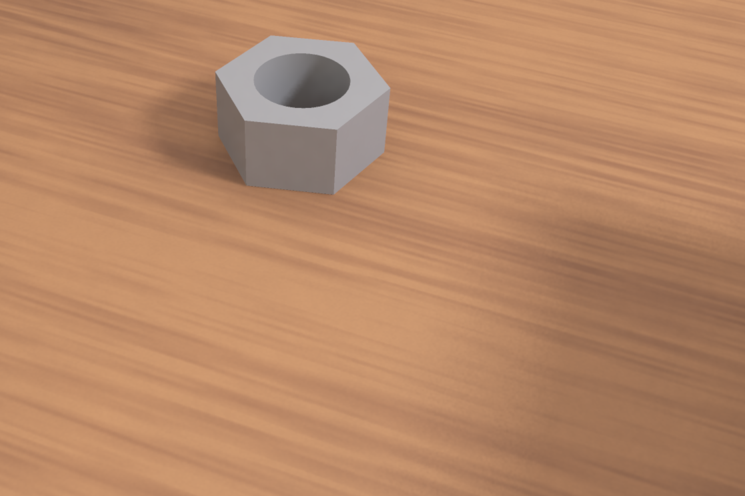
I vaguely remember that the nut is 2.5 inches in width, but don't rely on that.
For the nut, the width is 1.7 inches.
